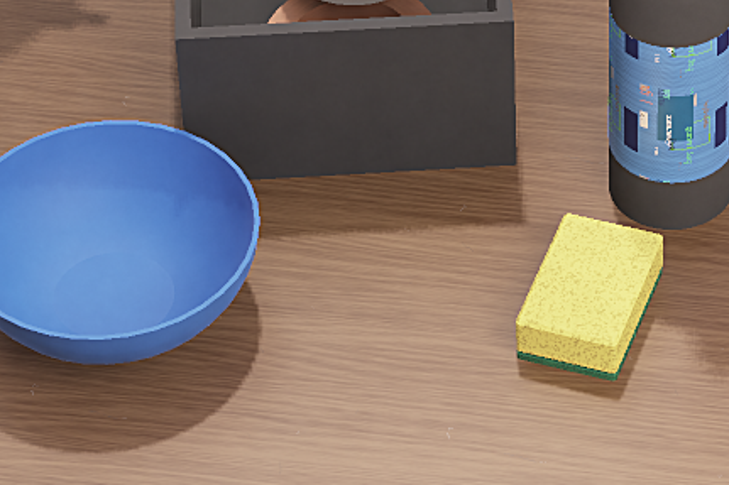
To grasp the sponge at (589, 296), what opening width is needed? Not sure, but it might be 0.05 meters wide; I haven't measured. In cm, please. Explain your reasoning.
Distance from the camera ~ 245.1 cm
Edges: (539, 275), (641, 319)
Size in the image = sqrt((641 - 539)**2 + (319 - 275)**2) = 111 px
Focal length ~ 4210 px
Real size = distance from the camera * size in the image / focal length = 245.1 * 111 / 4210 = 6.5 cm
